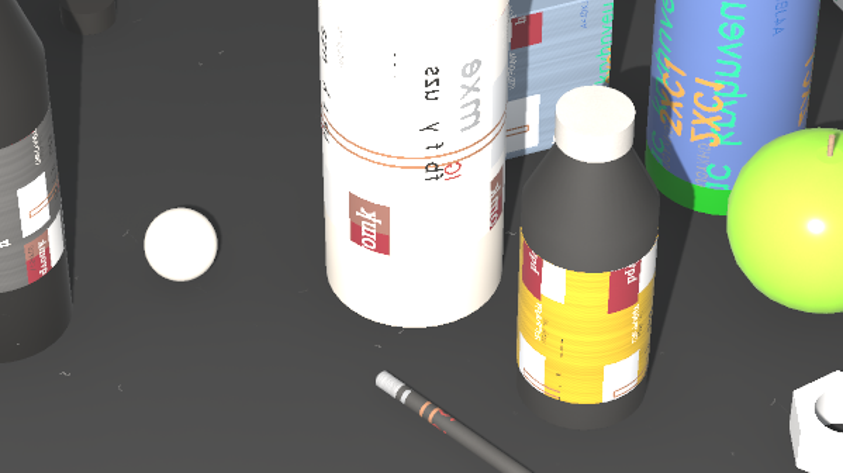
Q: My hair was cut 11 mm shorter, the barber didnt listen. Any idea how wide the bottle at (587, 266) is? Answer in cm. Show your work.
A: Depth ≈ 106.8 cm
Edge pixels: (519, 254), (655, 260)
Span in pixels = √((655 − 519)² + (260 − 254)²) = 136 px
Focal length ≈ 2750 px
Actual span = depth × span in pixels / focal length = 106.8 × 136 / 2750 = 5.3 cm
